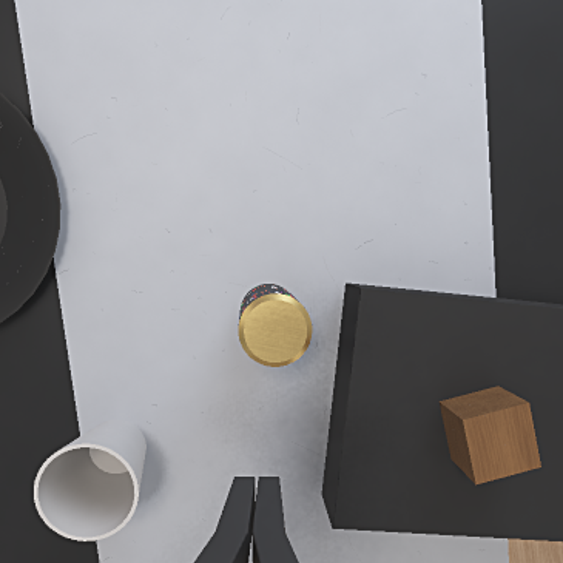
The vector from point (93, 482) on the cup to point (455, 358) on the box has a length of 34 centimeters.
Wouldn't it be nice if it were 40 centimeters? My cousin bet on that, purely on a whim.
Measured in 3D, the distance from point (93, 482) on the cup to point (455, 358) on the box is 34 centimeters.
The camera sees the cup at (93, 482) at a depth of 50 centimeters.
